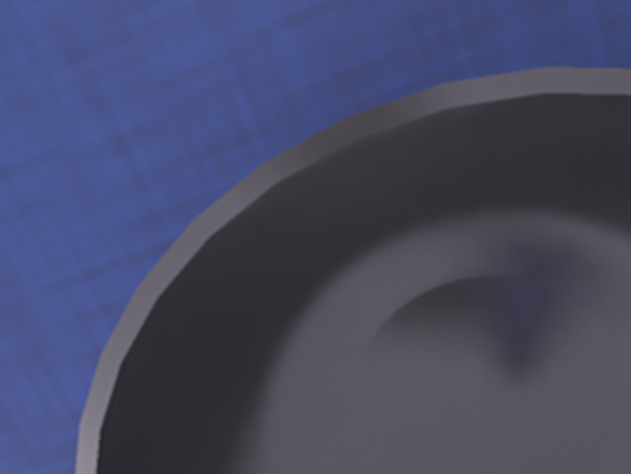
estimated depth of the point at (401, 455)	0.15 m
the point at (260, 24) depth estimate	0.13 m
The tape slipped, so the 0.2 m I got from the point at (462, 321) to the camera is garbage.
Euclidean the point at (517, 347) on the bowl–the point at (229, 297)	0.06 m
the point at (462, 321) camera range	0.14 m
